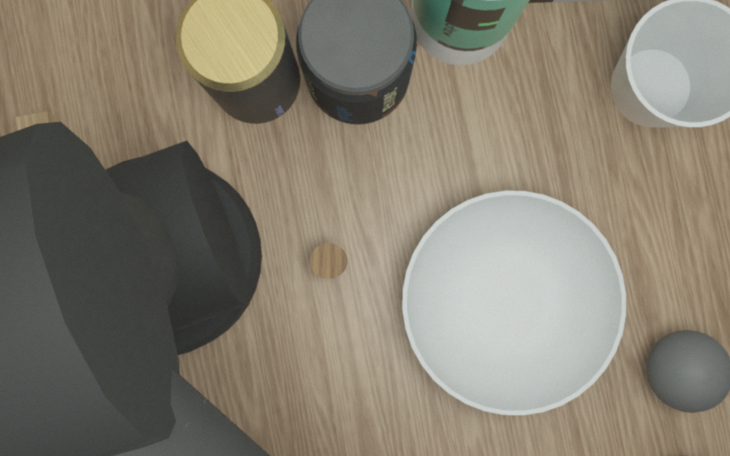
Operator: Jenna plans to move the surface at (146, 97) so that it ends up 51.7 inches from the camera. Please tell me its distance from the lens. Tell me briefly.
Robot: Estimated at 23.9 inches.
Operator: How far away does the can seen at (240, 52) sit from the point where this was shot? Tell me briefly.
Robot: Around 19.1 inches.
